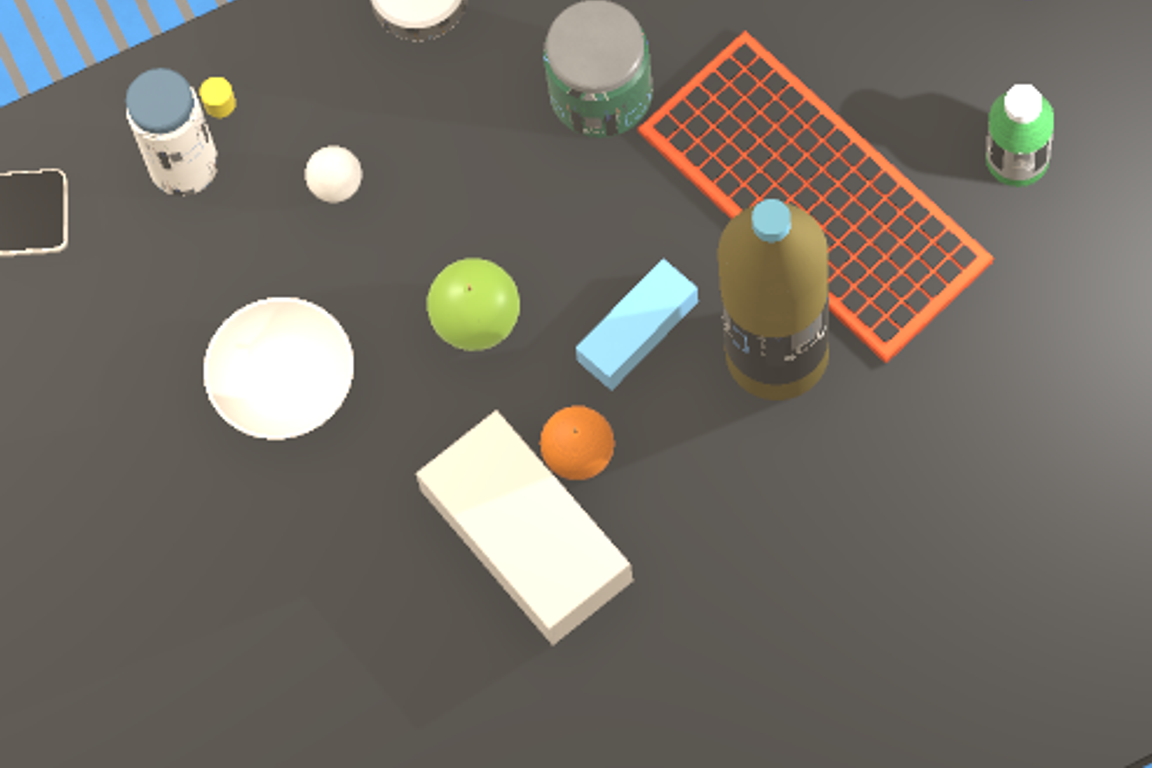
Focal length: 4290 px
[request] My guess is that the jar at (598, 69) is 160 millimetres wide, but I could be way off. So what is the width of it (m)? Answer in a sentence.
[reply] The span of the jar at (598, 69) from edge to edge is 0.09 metres.
